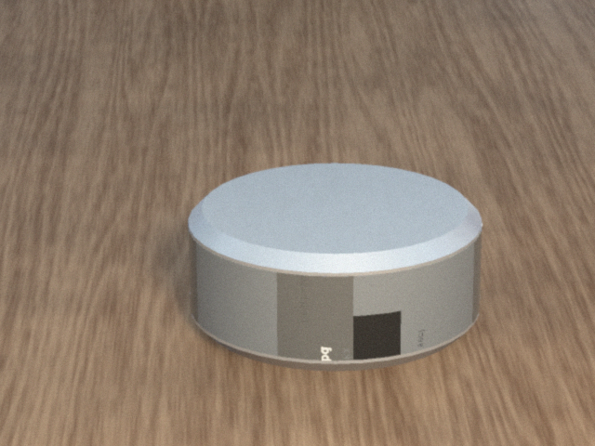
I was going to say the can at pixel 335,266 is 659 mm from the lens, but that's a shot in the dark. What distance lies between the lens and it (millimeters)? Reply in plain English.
Measured from the camera, the can at pixel 335,266 is 594 mm away.

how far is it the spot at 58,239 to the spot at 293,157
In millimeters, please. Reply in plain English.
A string stretched from the spot at 58,239 to the spot at 293,157 would measure 112 mm.

